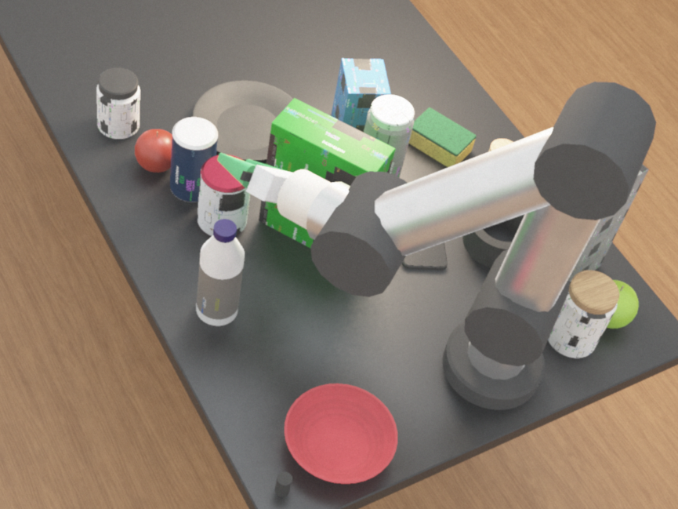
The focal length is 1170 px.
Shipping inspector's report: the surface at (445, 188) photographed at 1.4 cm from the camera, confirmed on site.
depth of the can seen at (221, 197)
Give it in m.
About 1.66 metres.
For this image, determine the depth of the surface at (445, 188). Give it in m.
I think there's been a mix-up: it looks like 1.35 metres, not 1.4 cm.
